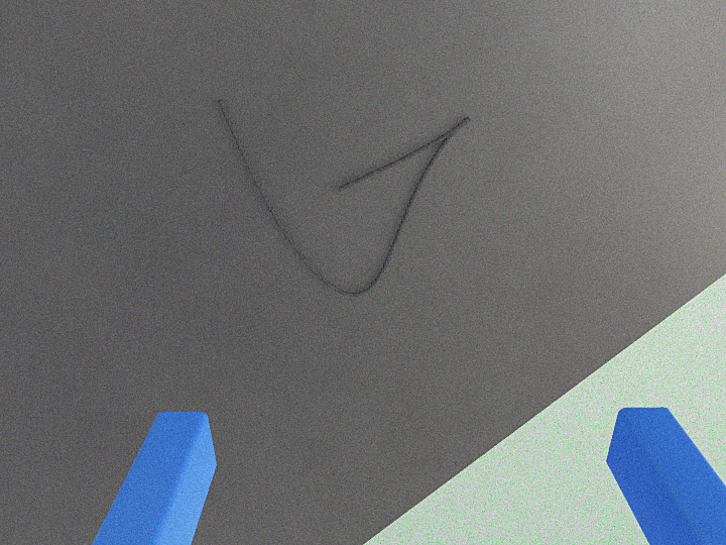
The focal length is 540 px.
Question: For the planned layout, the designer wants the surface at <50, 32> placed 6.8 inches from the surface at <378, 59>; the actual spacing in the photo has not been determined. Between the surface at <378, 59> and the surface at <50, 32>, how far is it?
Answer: approximately 7.6 inches

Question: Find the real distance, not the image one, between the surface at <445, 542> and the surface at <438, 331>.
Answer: approximately 68 inches

